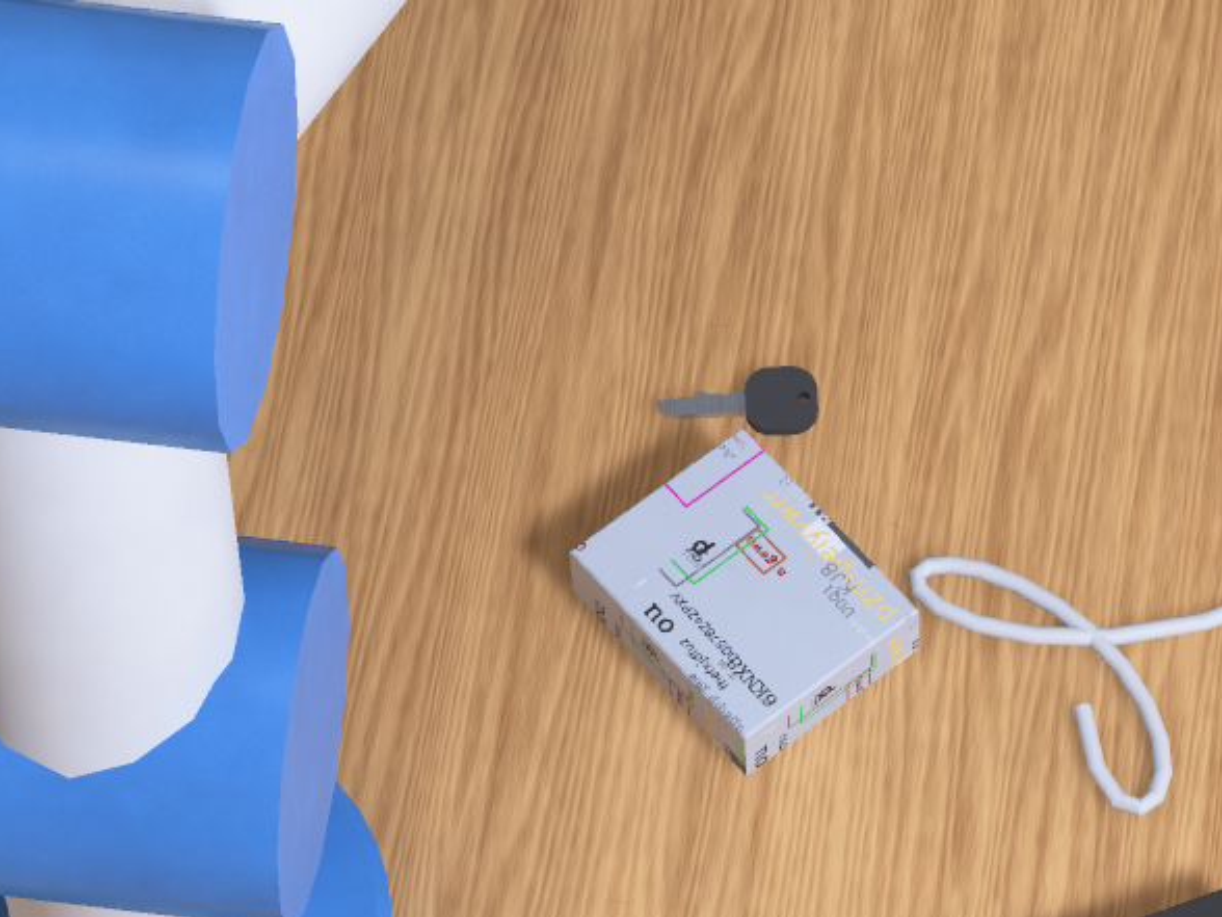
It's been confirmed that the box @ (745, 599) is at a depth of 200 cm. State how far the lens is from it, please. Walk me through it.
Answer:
Distance from the camera ≈ 200.0 cm (your figure)
There's nothing to calculate: the depth is 200.0 cm.
